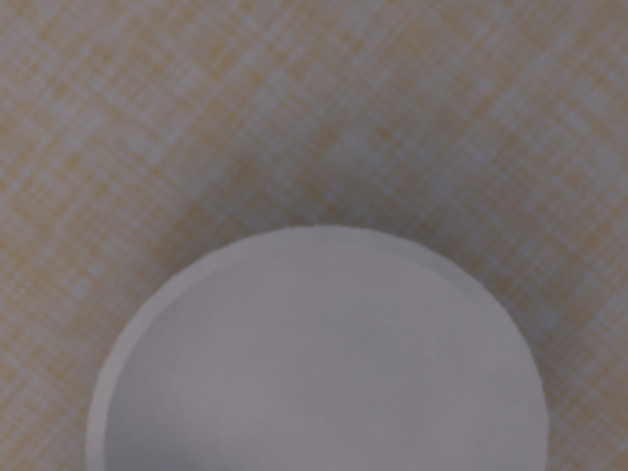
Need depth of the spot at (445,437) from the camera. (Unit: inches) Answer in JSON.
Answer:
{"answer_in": 7.3}
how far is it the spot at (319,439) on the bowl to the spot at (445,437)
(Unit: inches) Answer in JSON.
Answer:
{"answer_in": 0.9}
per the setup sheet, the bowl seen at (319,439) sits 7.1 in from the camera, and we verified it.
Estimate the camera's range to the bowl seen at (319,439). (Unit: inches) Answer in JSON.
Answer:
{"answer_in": 7.1}
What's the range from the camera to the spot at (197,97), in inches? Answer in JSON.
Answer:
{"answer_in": 6.6}
